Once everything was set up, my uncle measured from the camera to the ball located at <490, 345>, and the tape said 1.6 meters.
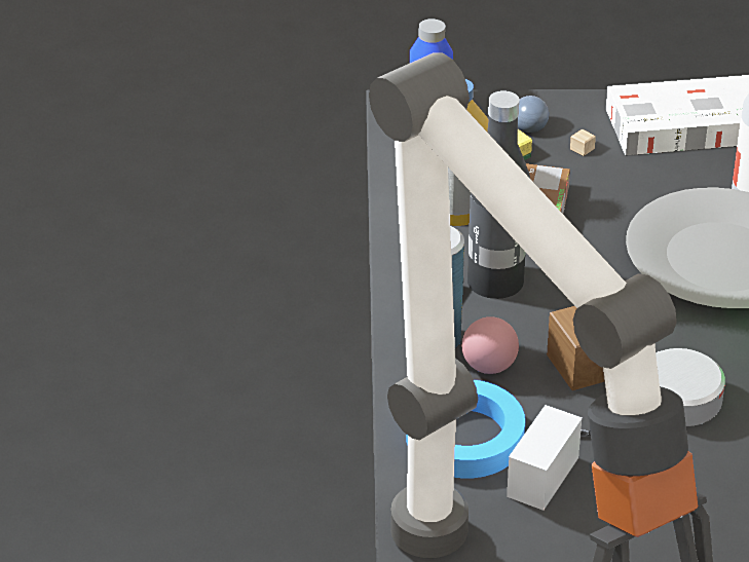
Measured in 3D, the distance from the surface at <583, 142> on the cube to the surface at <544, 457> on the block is 0.43 meters.
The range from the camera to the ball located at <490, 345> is 1.6 meters.
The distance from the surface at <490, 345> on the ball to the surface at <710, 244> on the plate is 0.26 meters.
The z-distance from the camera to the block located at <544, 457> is 1.5 meters.
